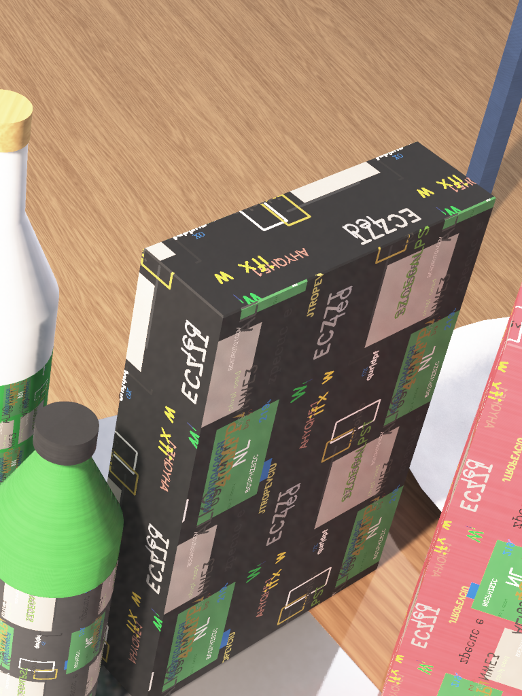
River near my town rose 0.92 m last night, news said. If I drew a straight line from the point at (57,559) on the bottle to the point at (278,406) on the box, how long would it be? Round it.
0.13 m
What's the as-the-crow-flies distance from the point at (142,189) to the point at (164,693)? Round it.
1.79 m
